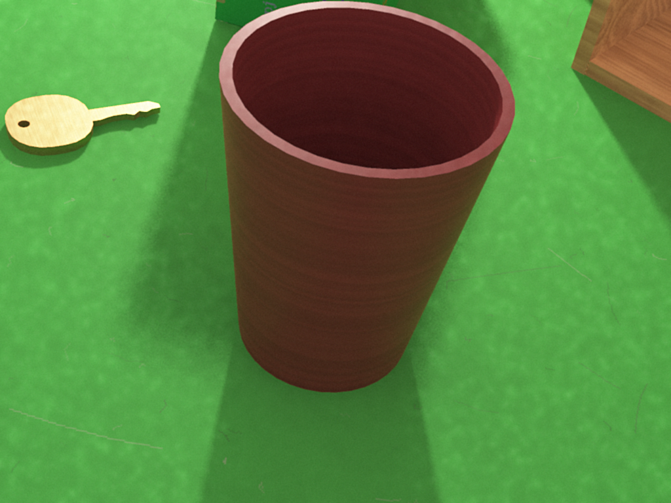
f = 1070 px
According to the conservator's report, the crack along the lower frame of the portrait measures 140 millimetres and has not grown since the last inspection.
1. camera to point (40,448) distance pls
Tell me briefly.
Close to 269 millimetres.
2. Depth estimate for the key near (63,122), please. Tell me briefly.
About 356 millimetres.
